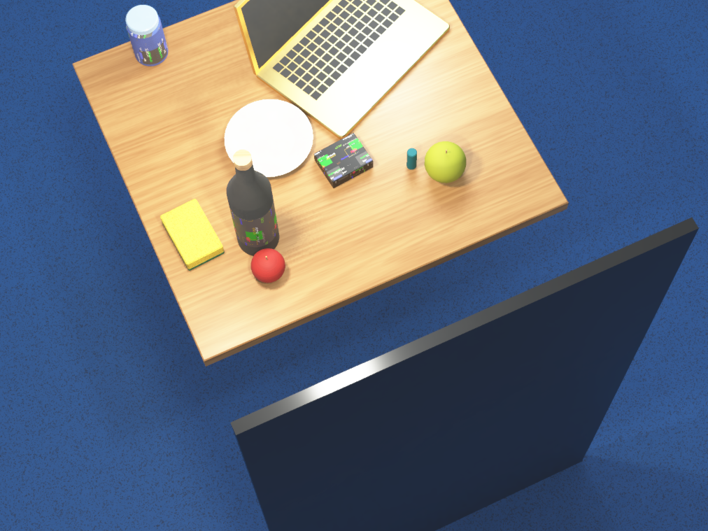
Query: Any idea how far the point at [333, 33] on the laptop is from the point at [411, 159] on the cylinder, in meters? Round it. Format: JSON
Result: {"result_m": 0.3}
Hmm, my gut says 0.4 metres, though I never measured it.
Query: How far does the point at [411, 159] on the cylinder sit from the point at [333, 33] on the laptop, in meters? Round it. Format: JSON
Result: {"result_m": 0.3}
